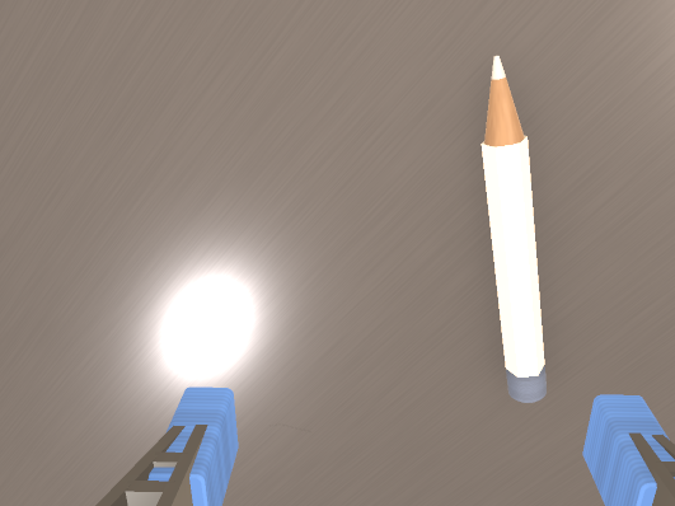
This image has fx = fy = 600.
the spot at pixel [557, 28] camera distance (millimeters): 129
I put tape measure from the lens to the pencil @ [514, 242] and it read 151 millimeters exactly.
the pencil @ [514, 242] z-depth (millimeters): 151
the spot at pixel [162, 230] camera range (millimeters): 172
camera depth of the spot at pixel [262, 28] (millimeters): 144
